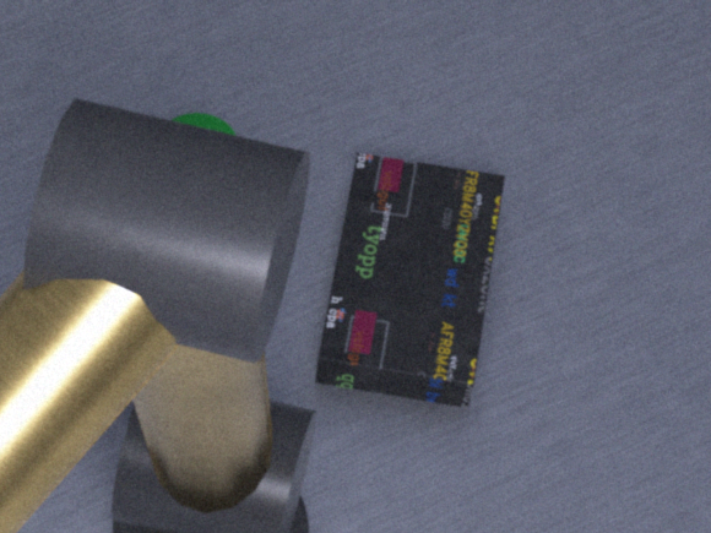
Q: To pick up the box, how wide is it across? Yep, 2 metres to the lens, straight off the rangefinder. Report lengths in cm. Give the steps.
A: Distance ≈ 200.0 cm, as given
Edges: (337, 267), (486, 292)
Apparent size = √((486 − 337)² + (292 − 267)²) = 151 px
Focal length ≈ 2430 px
True size = distance × apparent size ÷ focal length = 200.0 × 151 ÷ 2430 = 12.4 cm
